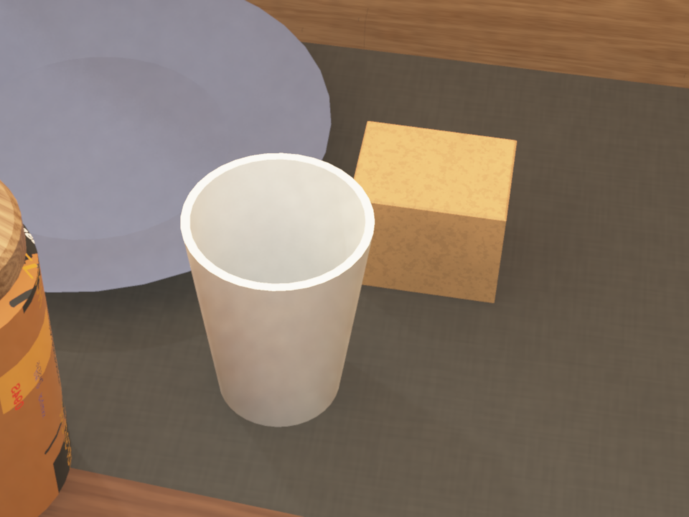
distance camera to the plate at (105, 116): 26.9 inches.
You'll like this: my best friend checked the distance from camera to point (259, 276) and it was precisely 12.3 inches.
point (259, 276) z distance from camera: 12.3 inches.
